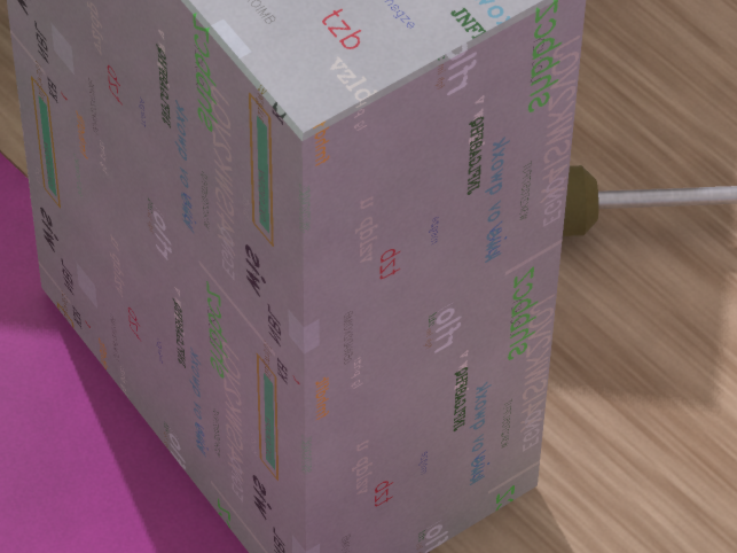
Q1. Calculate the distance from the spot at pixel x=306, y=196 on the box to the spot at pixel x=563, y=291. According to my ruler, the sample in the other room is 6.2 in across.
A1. about 6.9 in

